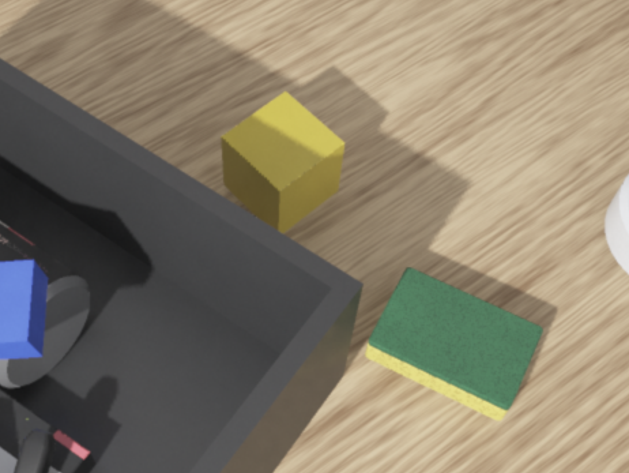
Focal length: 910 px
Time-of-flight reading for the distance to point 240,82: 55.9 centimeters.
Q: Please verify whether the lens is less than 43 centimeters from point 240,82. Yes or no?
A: No.
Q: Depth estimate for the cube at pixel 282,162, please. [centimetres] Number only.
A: 47.3
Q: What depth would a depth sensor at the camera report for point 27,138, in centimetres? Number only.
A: 45.6
